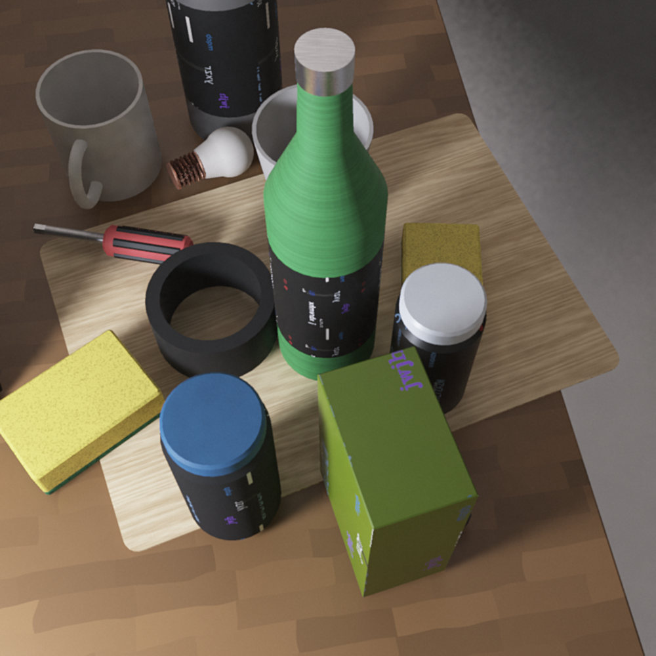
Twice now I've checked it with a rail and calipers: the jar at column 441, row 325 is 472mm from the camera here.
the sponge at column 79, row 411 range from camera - 535mm
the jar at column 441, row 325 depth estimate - 472mm
